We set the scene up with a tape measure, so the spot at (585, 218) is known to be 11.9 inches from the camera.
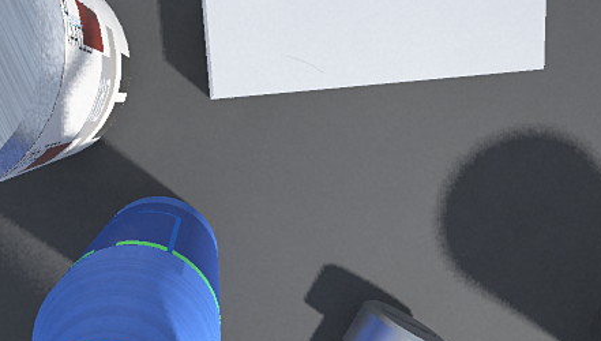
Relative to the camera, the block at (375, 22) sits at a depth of 9.3 inches.
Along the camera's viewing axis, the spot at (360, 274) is 11.4 inches out.
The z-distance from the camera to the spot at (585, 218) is 11.9 inches.
